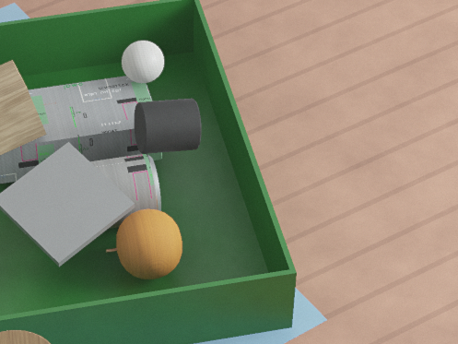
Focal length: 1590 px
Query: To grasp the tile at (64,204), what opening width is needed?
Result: ~0.09m
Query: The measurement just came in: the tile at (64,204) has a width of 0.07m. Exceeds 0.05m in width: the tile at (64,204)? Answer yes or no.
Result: yes
